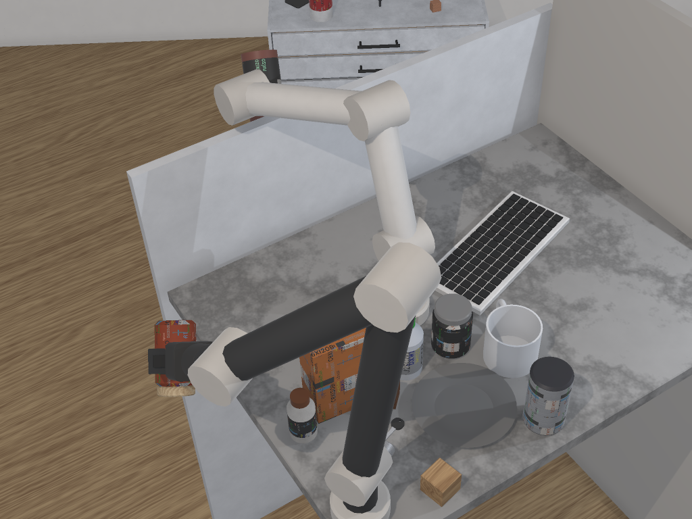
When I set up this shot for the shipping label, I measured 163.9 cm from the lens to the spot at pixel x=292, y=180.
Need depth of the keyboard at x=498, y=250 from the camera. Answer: 163.4 cm
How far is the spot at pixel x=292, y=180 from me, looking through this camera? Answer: 163.9 cm
